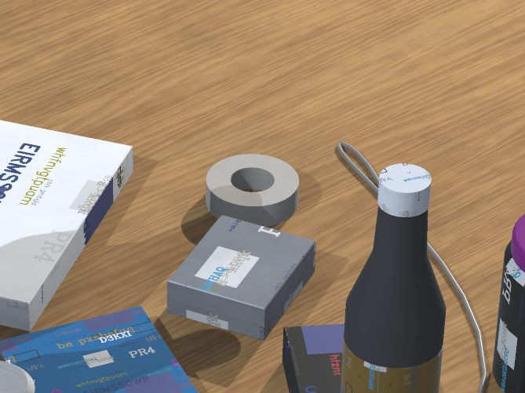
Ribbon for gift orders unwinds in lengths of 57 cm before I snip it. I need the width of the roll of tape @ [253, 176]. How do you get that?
Depth ≈ 178.7 cm
Edge pixels: (205, 180), (297, 196)
Size in the image = √((297 - 205)² + (196 - 180)²) = 93 px
Focal length ≈ 2470 px
Real size = depth · size in the image / focal length = 178.7 · 93 / 2470 = 6.7 cm
